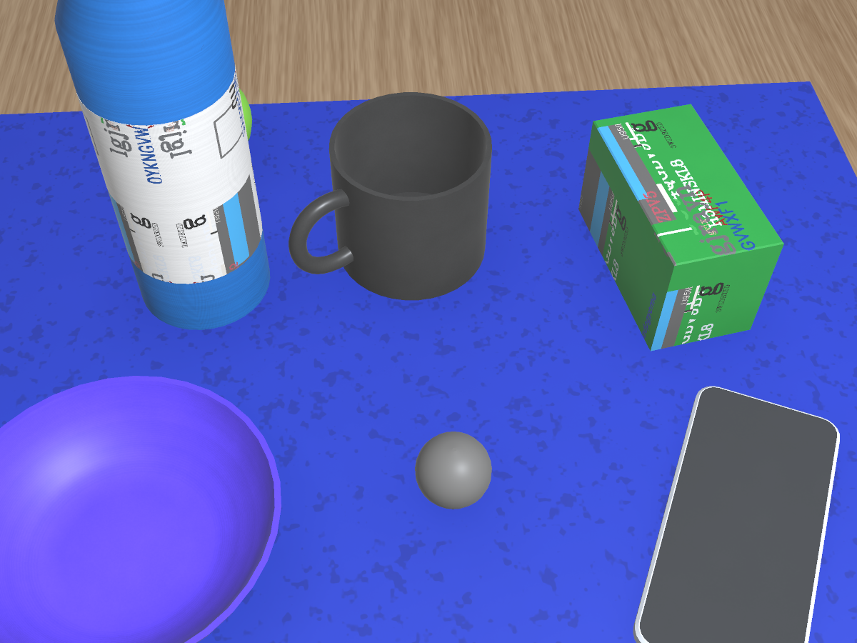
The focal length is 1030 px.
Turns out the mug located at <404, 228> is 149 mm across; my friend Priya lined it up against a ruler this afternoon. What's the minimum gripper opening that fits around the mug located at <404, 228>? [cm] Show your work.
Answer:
Real span ≈ 14.9 cm (given)
There's nothing to calculate: the width is 14.9 cm.
